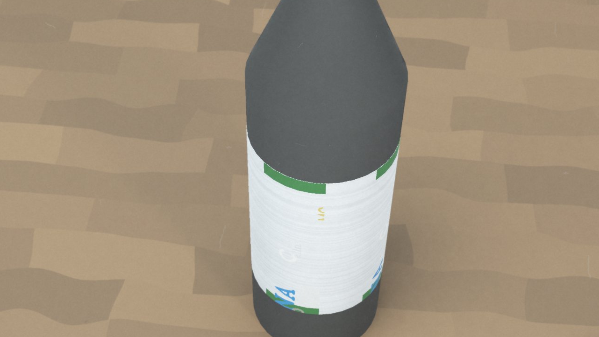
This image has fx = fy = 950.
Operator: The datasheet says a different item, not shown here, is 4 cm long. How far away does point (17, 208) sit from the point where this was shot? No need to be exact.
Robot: 63 cm
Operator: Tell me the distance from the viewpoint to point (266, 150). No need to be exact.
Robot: 45 cm
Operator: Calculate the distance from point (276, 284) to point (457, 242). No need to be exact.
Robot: 15 cm
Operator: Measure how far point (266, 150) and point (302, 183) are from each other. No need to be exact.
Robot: 2 cm
